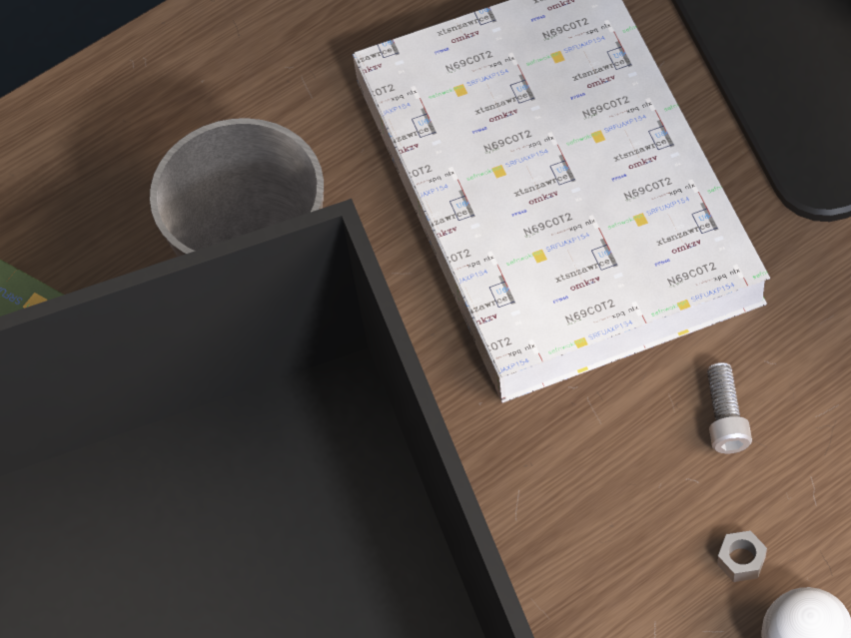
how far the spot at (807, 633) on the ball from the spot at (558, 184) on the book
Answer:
About 260 millimetres apart.
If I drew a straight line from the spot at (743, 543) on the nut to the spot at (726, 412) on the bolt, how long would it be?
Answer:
The distance is about 63 millimetres.
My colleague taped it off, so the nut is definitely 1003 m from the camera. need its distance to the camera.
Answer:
About 1003 millimetres, going by the photo. Is 1003 m a typo?
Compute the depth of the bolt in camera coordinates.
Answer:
Its depth is about 1026 millimetres.
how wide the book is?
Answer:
Looks like 140 millimetres.
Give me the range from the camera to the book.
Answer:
It's 1074 millimetres away.
